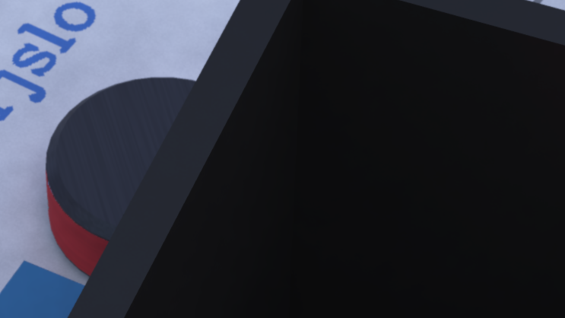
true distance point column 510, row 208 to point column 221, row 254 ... 0.097 meters
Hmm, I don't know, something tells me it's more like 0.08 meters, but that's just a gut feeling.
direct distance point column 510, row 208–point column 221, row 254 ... 0.097 meters
